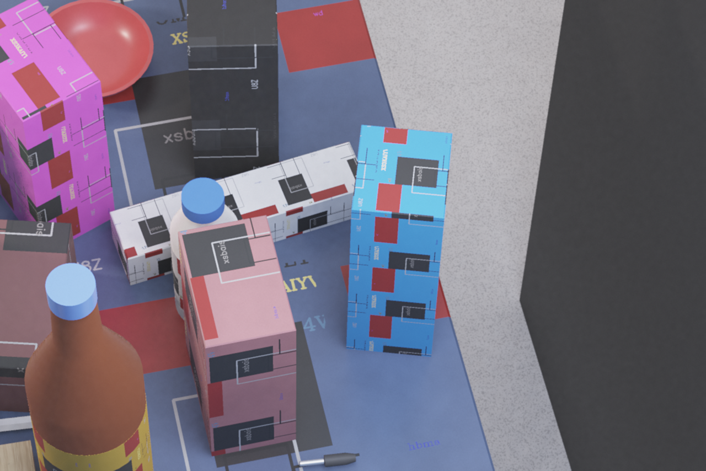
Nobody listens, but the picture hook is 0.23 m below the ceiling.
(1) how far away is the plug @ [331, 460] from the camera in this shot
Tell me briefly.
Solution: Measured from the camera, the plug @ [331, 460] is 1.77 m away.
